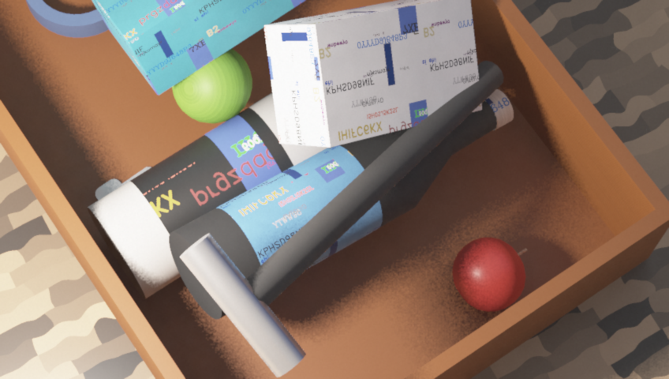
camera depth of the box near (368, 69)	128 cm
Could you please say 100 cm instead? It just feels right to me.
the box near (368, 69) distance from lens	128 cm
